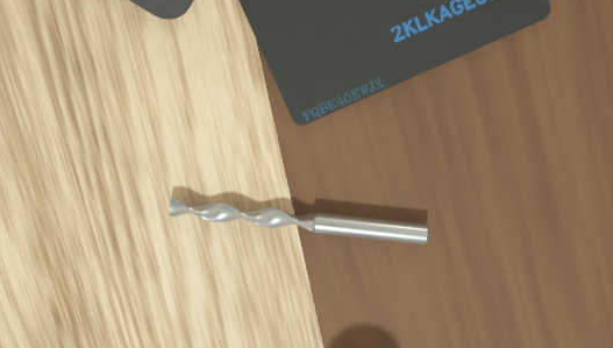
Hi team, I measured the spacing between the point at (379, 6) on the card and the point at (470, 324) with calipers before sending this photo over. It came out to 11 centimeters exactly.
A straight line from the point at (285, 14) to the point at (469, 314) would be 11.6 centimeters long.
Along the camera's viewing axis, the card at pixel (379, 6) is 19 centimeters out.
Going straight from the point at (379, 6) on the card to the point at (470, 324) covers 11 centimeters.
